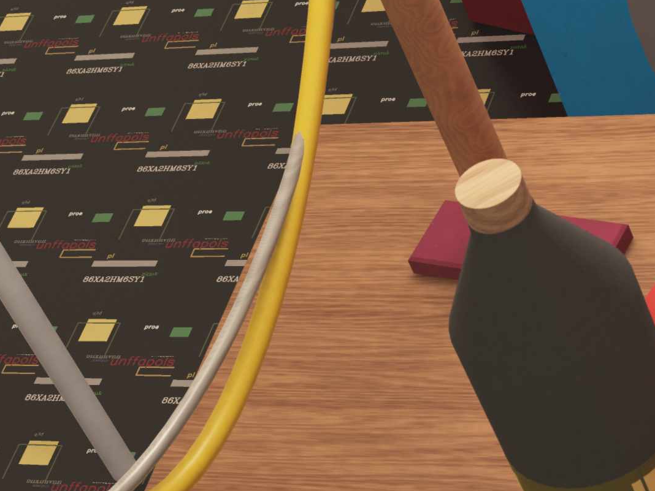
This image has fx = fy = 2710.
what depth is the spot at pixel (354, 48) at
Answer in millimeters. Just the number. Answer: 3042
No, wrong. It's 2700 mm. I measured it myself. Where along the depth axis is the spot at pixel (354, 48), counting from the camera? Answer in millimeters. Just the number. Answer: 2700
